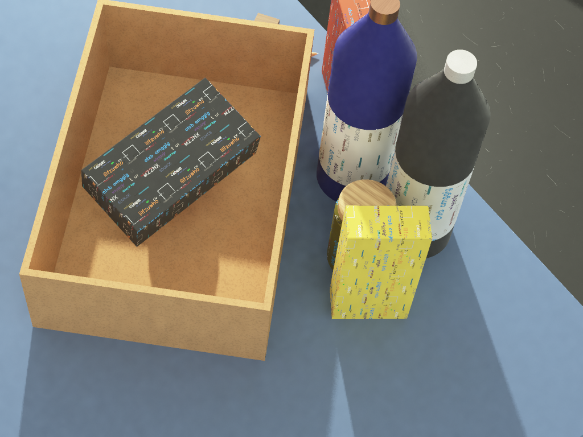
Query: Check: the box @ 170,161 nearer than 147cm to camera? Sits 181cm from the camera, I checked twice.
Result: No
